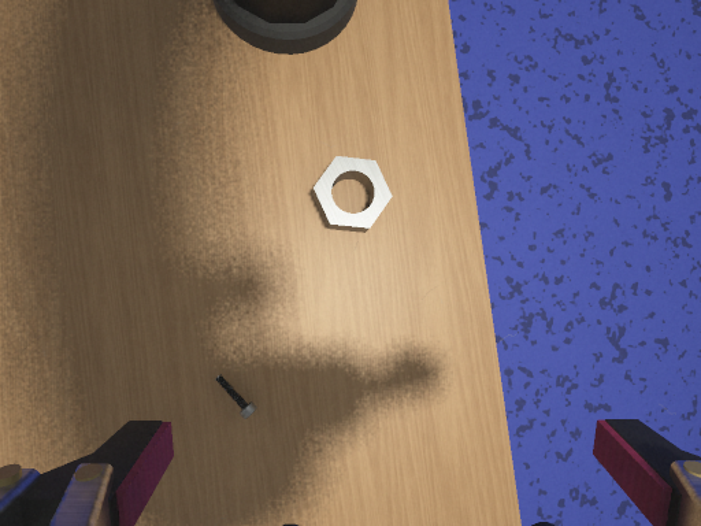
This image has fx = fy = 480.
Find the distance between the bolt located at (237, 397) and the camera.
26.7 centimetres.
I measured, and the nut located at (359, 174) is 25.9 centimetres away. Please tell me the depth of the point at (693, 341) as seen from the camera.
29 centimetres.
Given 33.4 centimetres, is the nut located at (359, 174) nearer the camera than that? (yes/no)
Yes.
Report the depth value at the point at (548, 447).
27.7 centimetres.
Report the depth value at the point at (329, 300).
26.7 centimetres.
